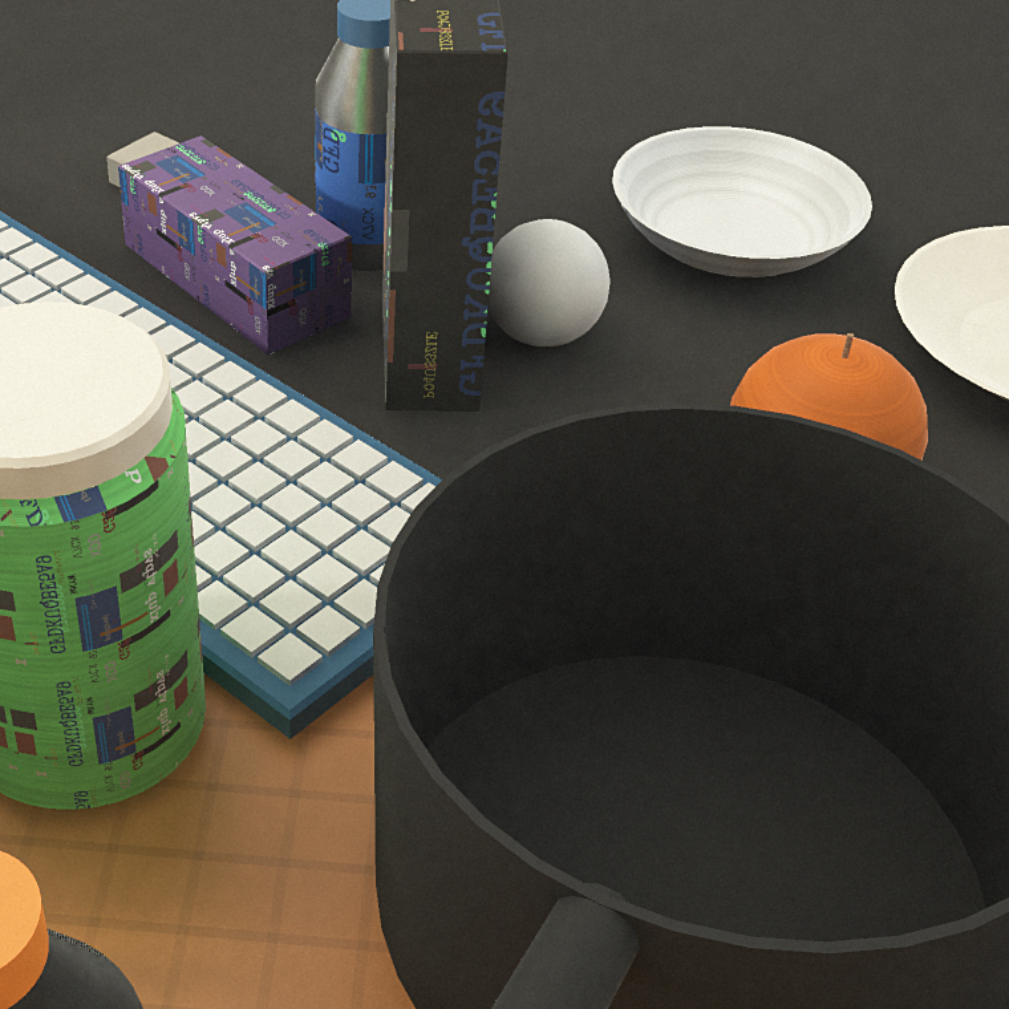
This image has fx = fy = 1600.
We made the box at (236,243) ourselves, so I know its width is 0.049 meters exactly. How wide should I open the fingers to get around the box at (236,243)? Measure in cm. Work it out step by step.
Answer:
Physical size = 4.9 cm (as stated)
No estimate is needed, so the answer is 4.9 cm.
